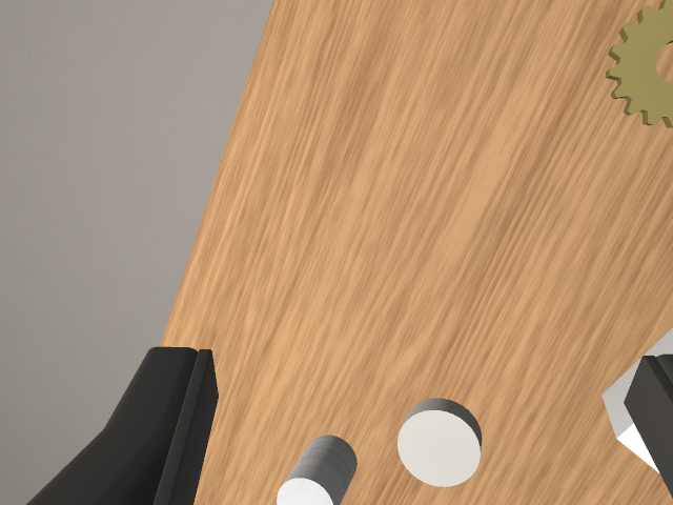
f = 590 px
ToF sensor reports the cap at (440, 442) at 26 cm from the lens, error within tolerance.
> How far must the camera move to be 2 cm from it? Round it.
24 cm
